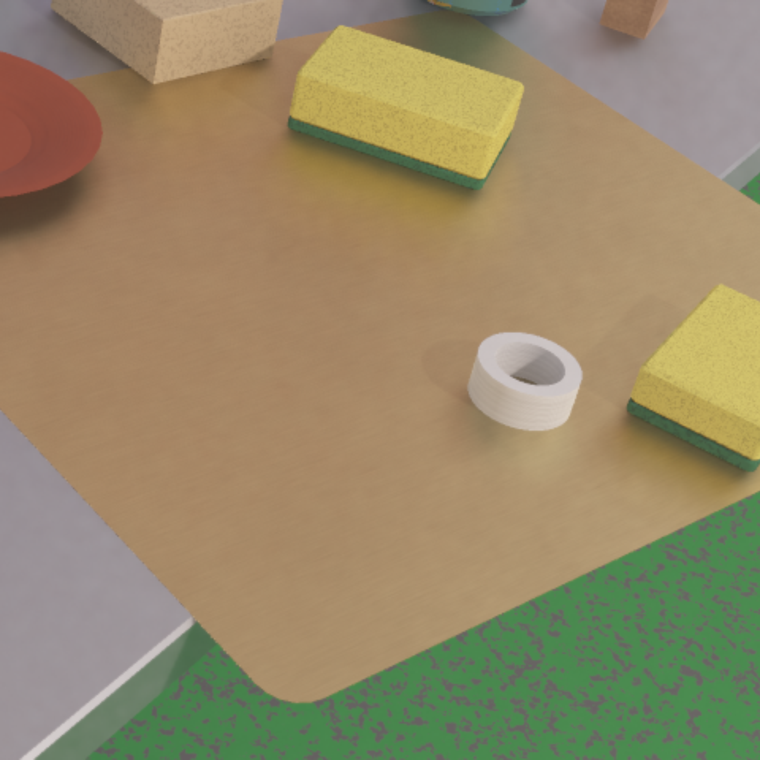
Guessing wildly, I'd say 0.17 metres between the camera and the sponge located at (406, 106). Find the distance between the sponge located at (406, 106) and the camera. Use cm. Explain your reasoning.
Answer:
Actual size ≈ 11.5 cm
Opposite edges: (300, 71), (507, 139)
Apparent size = √((507 − 300)² + (139 − 71)²) = 218 px
Focal length ≈ 1790 px
Depth = focal length × actual size / apparent size = 1790 × 11.5 / 218 = 94.4 cm
